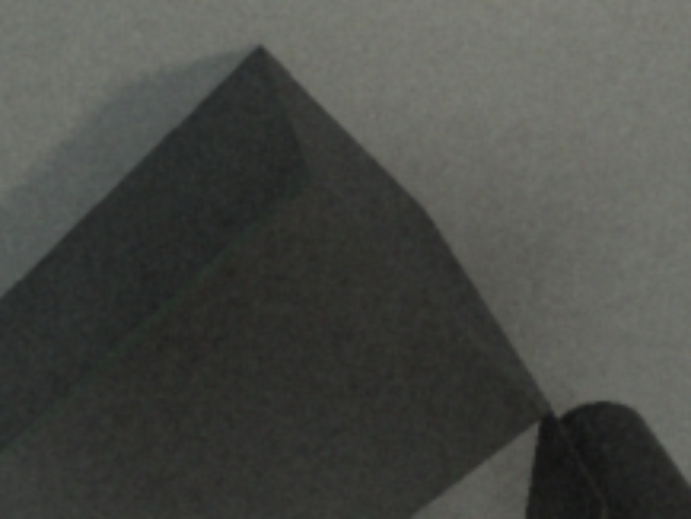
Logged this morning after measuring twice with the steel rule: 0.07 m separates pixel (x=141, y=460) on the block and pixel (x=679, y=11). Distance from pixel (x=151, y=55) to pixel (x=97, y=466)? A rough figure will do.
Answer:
0.04 m
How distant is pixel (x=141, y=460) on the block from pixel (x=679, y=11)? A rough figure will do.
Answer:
I get 0.07 m.
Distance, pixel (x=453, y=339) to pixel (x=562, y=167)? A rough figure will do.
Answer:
0.05 m
